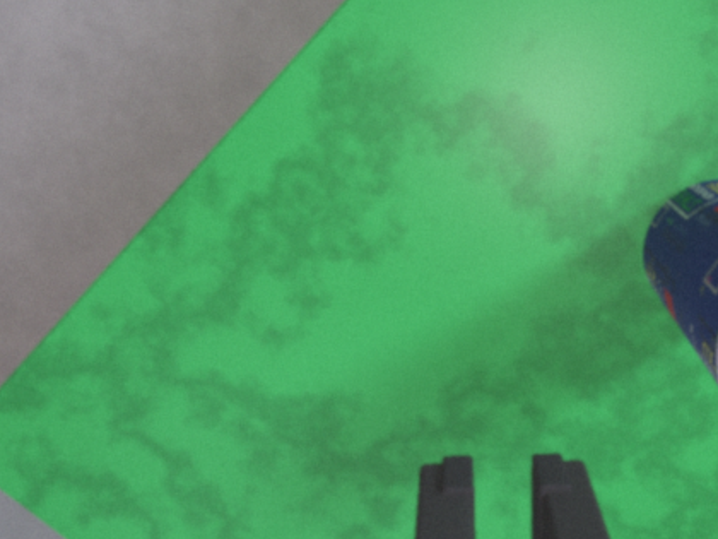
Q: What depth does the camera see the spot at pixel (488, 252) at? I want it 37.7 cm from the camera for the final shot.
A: 33.1 cm
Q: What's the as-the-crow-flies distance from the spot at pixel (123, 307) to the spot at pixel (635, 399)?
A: 26.3 cm
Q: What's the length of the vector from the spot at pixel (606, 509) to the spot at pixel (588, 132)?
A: 20.1 cm
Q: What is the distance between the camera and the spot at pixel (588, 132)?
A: 30.6 cm
